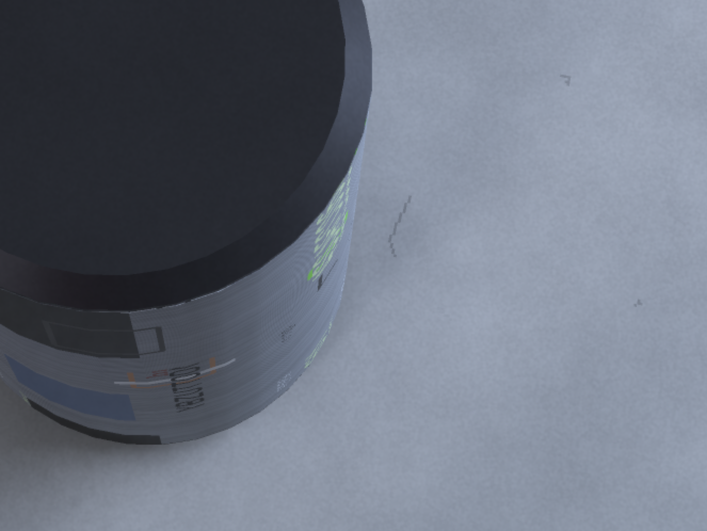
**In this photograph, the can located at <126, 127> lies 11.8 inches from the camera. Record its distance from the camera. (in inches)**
11.8 inches

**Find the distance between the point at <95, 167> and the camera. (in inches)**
11.7 inches

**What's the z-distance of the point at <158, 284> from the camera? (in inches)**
11.6 inches

